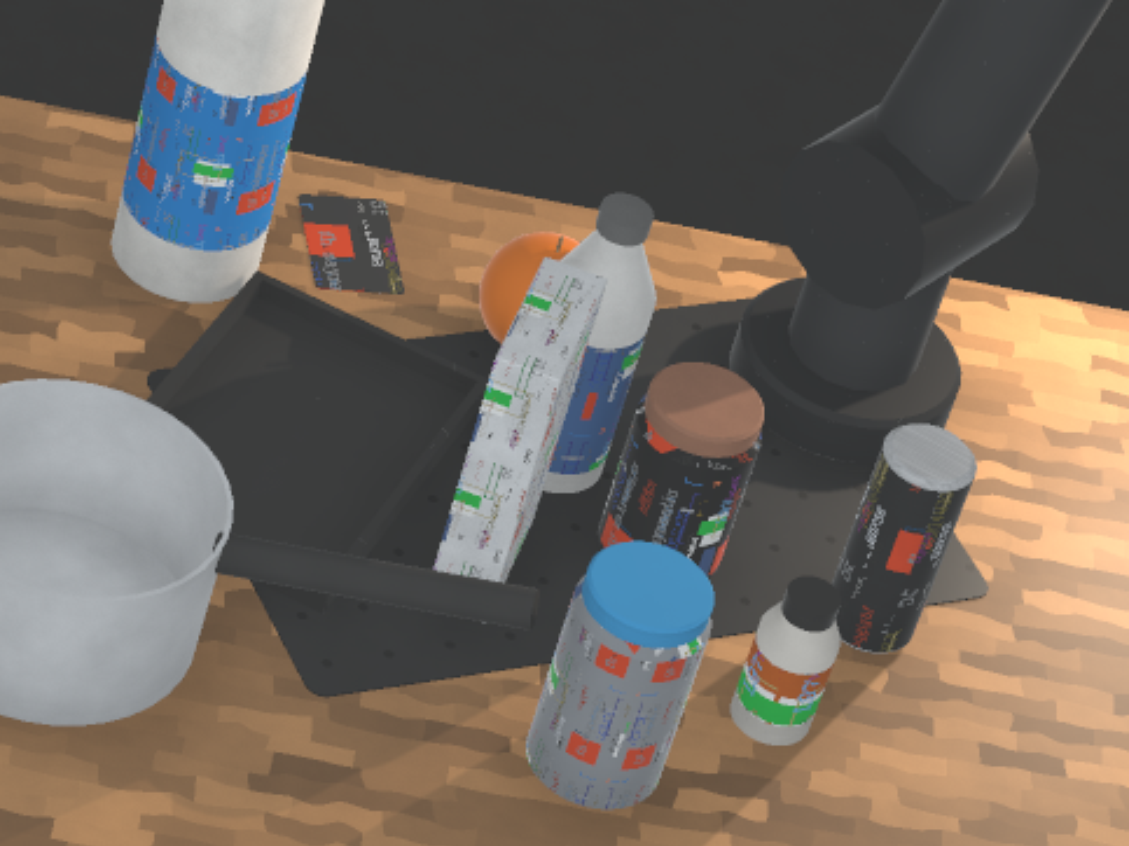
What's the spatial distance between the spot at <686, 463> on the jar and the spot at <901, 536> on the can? About 0.12m
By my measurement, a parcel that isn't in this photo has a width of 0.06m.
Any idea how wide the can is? About 0.05m
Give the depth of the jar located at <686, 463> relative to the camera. About 2.71m
